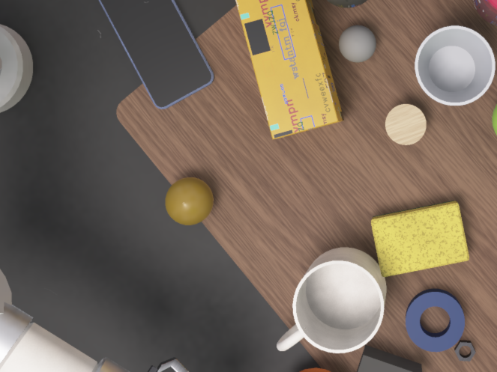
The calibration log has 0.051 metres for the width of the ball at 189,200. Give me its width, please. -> 0.051 metres.
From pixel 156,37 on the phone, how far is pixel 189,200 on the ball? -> 0.192 metres.
